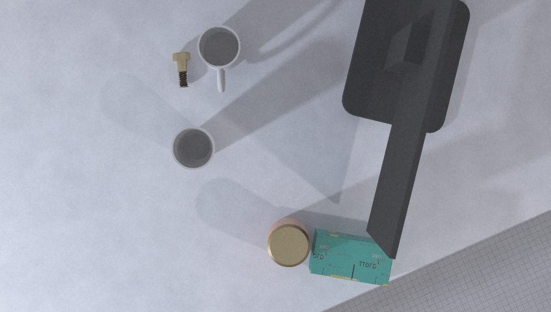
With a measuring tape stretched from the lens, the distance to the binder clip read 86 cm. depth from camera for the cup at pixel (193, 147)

179 cm

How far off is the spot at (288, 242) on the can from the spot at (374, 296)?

85 cm

